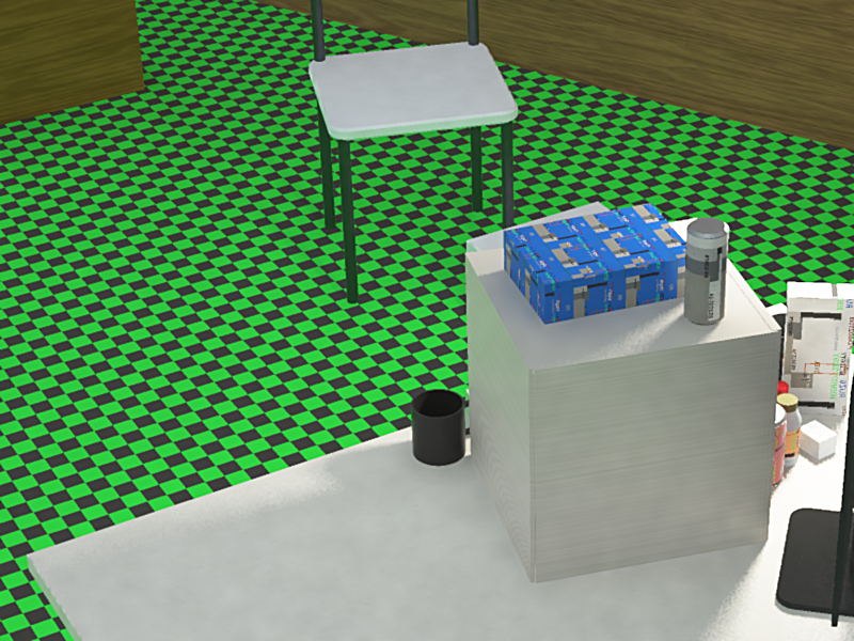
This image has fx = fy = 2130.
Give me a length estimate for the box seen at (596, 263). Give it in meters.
The span of the box seen at (596, 263) along its longest direction is 0.23 metres.
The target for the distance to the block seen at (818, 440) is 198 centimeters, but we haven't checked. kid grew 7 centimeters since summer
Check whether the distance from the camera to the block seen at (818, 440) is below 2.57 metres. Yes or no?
no
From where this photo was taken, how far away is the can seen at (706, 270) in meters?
The can seen at (706, 270) has a depth from the camera of 2.7 metres.
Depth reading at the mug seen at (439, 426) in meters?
The range from the camera to the mug seen at (439, 426) is 3.05 metres.
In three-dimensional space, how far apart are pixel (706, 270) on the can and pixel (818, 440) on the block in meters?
The Euclidean distance from pixel (706, 270) on the can to pixel (818, 440) on the block measures 0.47 metres.
